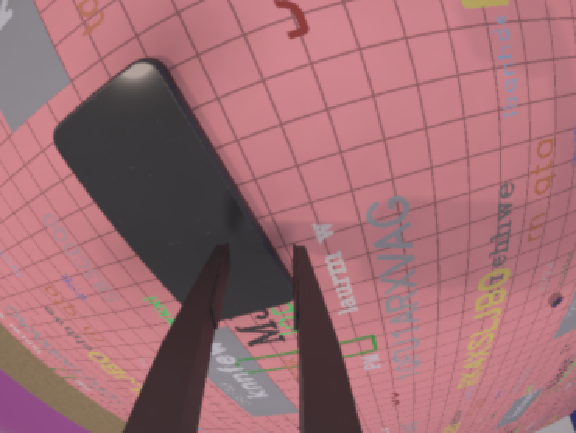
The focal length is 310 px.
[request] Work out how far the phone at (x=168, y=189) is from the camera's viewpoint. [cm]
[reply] 14
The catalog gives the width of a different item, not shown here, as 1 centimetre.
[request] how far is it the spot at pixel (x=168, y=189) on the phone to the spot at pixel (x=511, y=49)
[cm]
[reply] 17.8
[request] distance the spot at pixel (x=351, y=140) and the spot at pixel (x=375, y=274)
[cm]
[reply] 8.5
